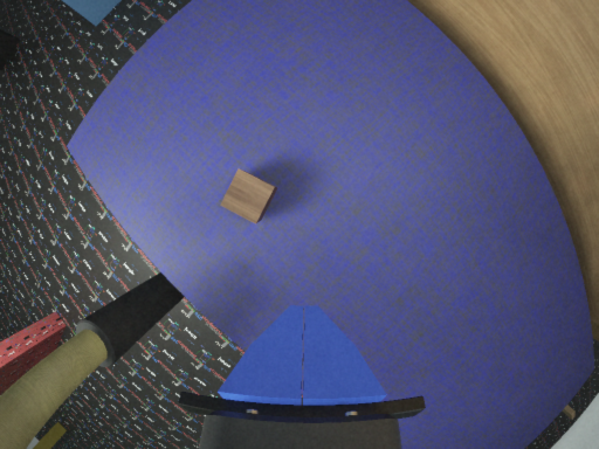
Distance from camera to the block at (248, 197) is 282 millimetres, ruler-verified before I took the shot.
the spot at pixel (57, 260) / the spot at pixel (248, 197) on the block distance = 1657 millimetres
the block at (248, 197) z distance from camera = 282 millimetres
